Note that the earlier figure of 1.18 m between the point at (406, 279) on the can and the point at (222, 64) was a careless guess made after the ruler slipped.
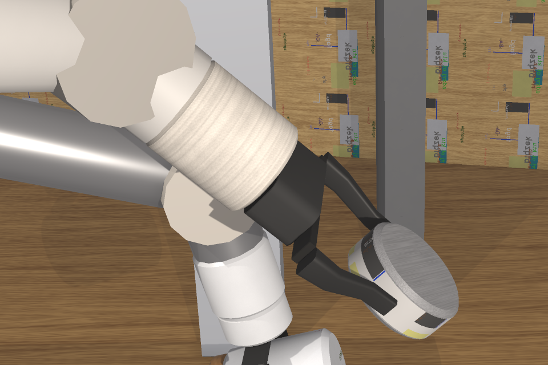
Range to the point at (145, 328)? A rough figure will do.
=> 2.75 m
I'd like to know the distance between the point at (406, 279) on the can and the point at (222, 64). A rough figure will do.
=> 1.6 m
